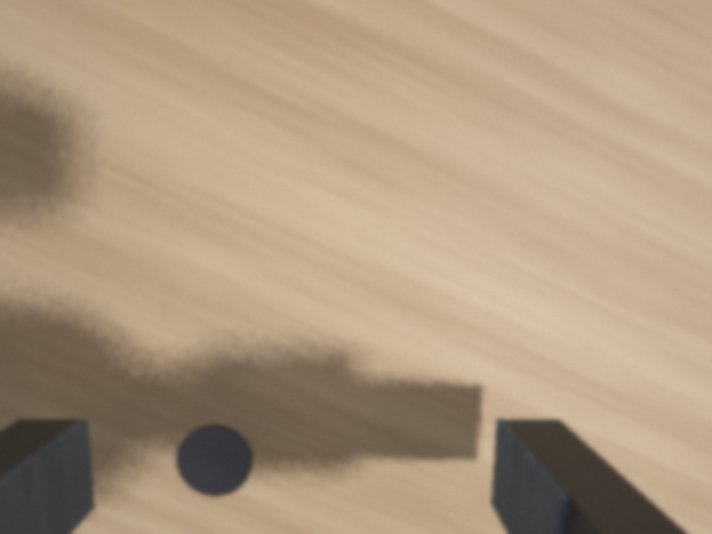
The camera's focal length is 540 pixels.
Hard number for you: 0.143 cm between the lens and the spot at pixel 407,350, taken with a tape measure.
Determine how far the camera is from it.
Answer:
I think there's been a mix-up: it looks like 0.143 m, not 0.143 cm.
